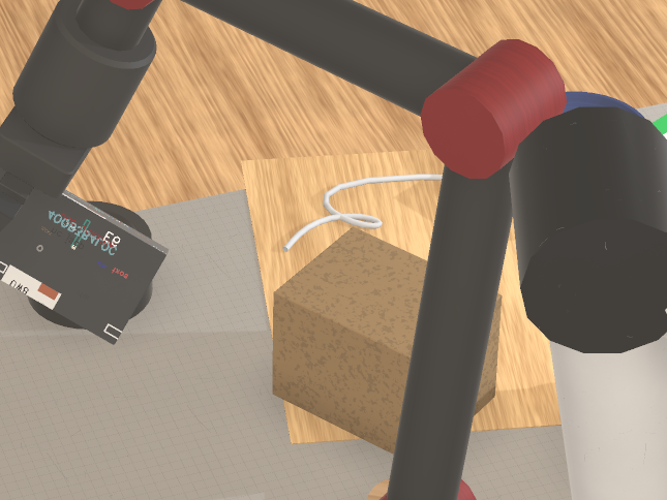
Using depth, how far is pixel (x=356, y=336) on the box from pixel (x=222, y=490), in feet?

About 0.5 ft.

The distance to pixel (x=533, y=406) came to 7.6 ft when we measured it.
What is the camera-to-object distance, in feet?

It's 7.6 ft, as stated.

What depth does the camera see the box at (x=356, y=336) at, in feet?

It's 7.3 ft away.

